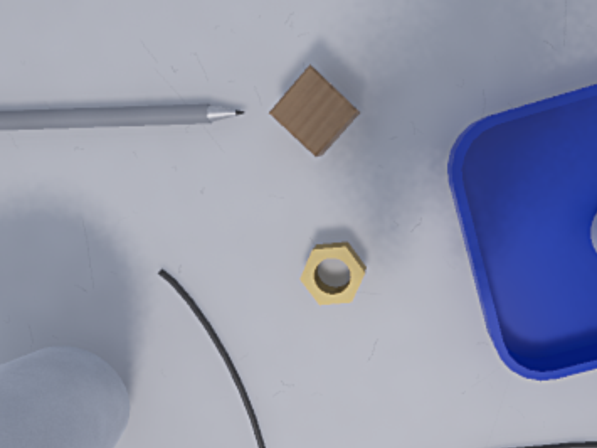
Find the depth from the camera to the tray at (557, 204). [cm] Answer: The tray at (557, 204) is at a depth of 24.1cm.
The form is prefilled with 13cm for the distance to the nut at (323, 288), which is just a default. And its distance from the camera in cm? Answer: In camera coordinates, the nut at (323, 288) has a depth of 25.9cm.
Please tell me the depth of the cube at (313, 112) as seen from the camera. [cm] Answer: The depth of the cube at (313, 112) is 23.2cm.
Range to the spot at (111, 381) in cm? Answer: Relative to the camera, the spot at (111, 381) sits at a depth of 28.3cm.
